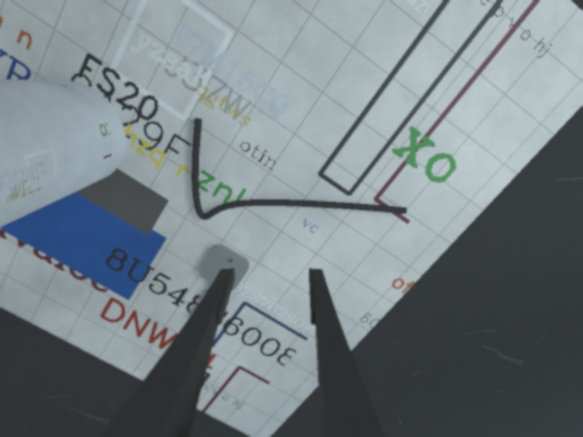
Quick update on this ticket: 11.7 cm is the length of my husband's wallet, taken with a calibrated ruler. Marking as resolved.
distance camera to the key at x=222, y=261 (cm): 21.8
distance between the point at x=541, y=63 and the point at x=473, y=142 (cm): 4.7
